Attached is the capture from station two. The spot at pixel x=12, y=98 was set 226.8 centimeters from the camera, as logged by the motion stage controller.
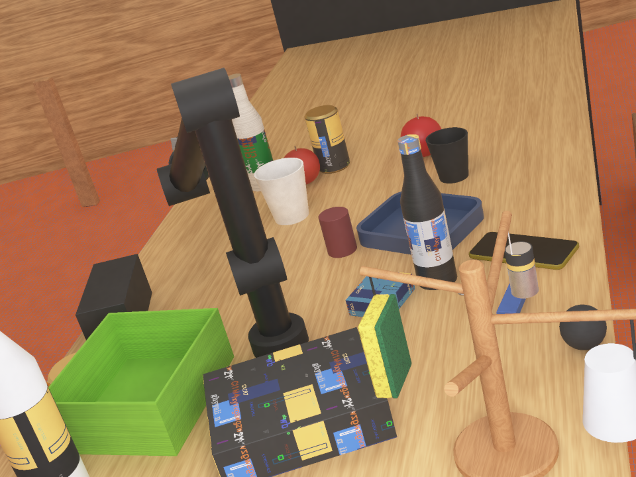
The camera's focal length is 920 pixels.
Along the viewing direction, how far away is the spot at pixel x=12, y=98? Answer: Measured from the camera, the spot at pixel x=12, y=98 is 226.8 centimeters away.
